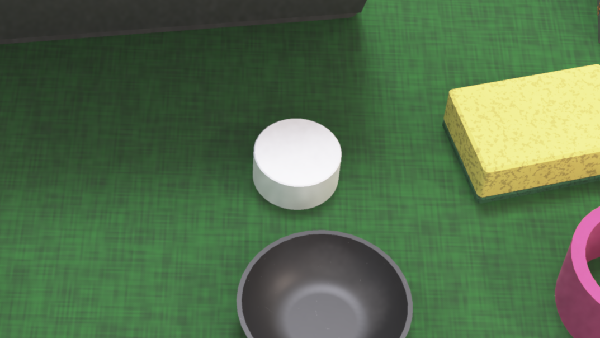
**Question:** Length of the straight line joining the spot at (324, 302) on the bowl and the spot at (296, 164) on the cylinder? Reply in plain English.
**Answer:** Roughly 0.096 m.

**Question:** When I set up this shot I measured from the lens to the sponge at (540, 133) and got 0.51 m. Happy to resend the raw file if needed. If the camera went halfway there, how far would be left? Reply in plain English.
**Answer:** It works out to 0.255 m.

